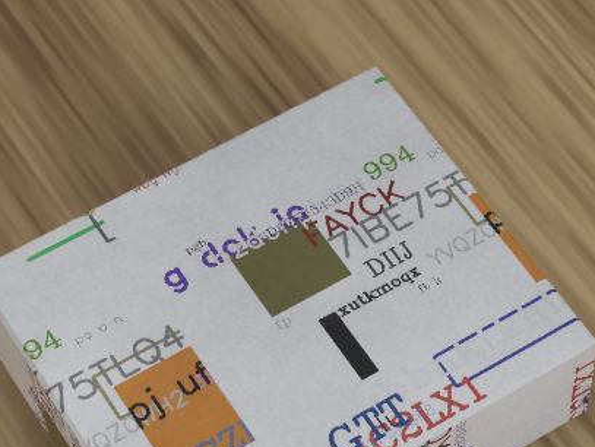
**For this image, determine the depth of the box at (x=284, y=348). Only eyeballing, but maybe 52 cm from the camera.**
39.9 cm

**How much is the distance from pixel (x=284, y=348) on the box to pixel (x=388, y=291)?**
2.2 cm

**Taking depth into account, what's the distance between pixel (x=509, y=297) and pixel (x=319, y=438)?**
4.4 cm

